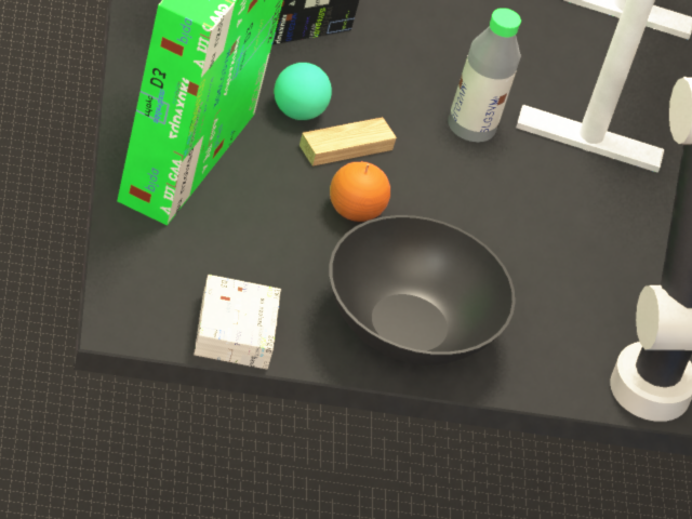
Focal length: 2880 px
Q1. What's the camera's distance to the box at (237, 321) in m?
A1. 2.78 meters.

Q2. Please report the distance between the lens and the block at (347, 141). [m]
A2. 3.01 meters.

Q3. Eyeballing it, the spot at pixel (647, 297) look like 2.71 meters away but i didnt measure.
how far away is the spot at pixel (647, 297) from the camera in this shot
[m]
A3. 2.79 meters.

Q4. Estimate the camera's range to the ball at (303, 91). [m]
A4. 3 meters.

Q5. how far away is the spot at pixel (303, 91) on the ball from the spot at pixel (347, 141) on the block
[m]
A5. 0.07 meters.

